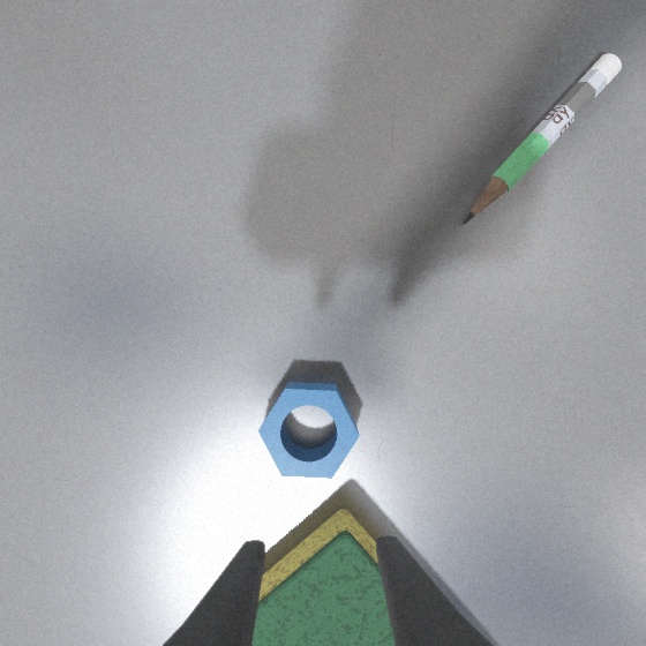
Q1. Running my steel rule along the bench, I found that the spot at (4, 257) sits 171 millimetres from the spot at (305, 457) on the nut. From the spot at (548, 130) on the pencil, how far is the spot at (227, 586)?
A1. 220 millimetres

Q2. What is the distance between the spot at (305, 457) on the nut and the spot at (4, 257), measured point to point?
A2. 171 millimetres

